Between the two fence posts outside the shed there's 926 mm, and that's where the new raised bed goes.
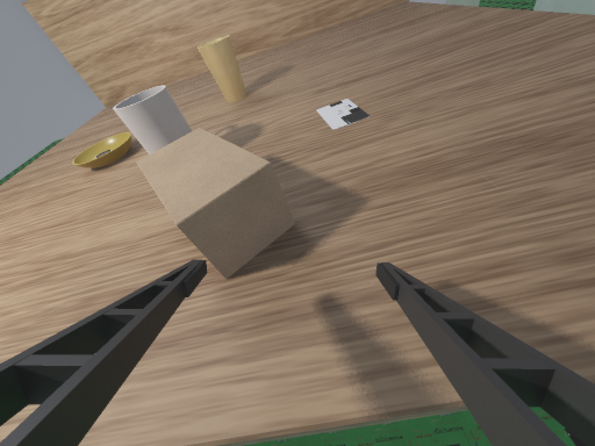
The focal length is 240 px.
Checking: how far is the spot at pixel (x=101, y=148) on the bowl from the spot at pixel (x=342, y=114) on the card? I'd say 514 mm.
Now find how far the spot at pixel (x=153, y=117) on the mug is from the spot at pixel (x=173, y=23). Just about 808 mm.
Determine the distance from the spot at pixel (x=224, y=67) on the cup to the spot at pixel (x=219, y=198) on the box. They're about 455 mm apart.
